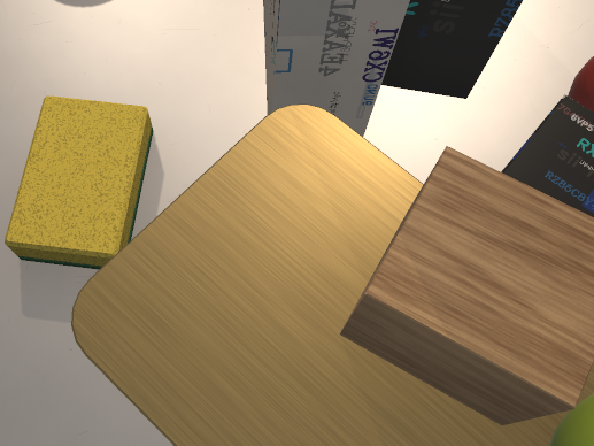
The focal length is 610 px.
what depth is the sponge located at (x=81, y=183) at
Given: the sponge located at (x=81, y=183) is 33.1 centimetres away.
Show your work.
Distance from the camera = 33.1 cm, as given
Answer: 33.1 cm
